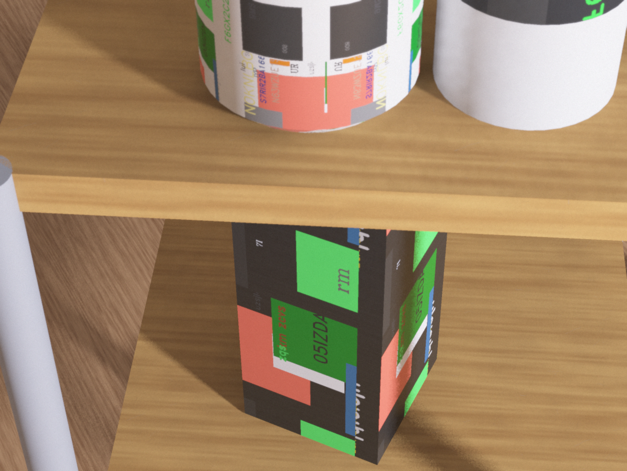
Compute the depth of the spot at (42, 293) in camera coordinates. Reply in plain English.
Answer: Looks like 41.3 in.
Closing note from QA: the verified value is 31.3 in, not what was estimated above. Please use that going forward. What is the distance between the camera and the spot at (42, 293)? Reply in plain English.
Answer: 31.3 in from the camera.
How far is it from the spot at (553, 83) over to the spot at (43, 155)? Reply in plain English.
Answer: It comes to 4.7 in.
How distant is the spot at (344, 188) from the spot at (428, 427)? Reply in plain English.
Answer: Straight line: 7.7 in.
